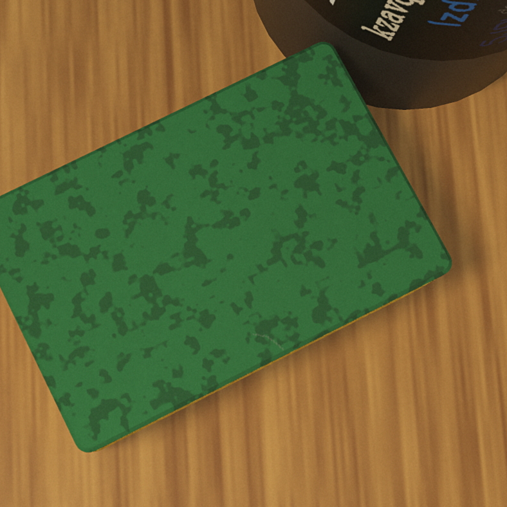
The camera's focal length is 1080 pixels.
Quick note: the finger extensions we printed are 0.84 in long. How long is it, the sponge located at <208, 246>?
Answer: Around 3.9 in.
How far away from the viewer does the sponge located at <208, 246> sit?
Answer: Around 10.2 in.
